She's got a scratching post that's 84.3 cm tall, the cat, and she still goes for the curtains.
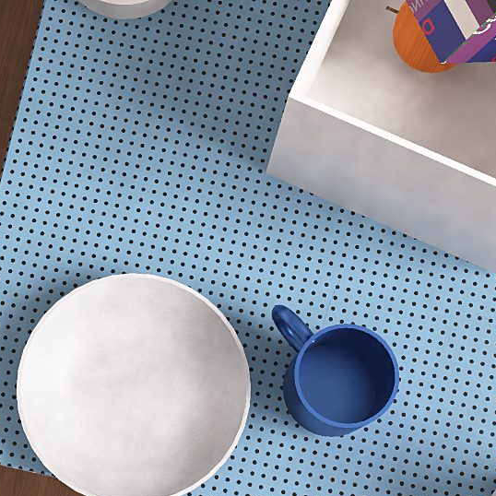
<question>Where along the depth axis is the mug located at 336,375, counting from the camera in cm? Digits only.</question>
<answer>93.1</answer>
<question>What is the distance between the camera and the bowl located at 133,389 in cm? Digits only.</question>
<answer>92.9</answer>
